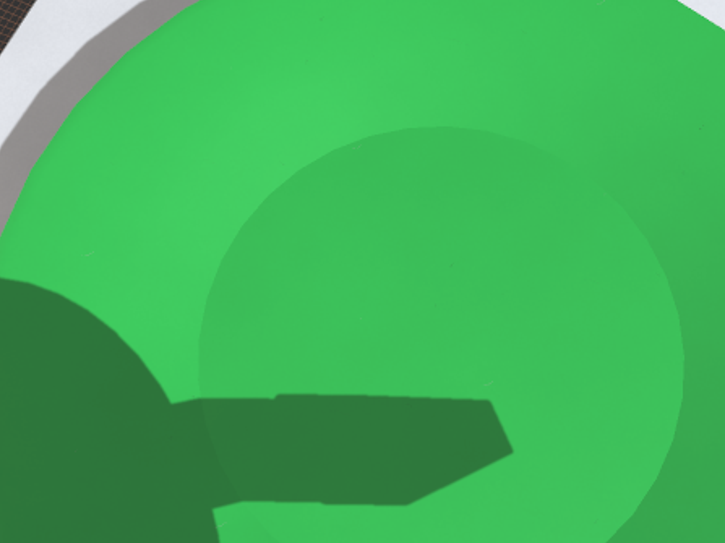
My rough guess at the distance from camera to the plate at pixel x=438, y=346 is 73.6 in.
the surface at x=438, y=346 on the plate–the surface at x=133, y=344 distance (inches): 2.8
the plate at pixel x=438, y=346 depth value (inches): 7.3
